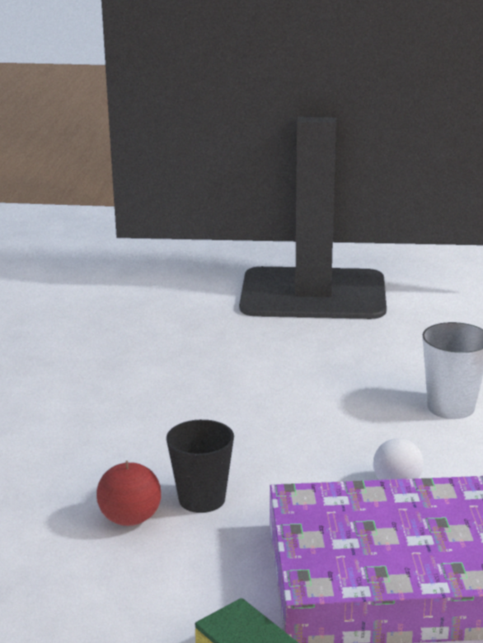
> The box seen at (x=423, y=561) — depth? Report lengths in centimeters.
approx. 111 cm
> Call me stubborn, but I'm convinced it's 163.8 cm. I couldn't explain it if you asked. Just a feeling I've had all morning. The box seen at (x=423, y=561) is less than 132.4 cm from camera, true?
yes
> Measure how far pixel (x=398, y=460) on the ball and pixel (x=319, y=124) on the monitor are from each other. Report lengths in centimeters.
approx. 56.5 cm
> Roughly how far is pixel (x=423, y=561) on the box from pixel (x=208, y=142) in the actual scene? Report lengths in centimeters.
approx. 79.4 cm
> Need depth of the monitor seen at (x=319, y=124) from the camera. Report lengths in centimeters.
approx. 164.4 cm
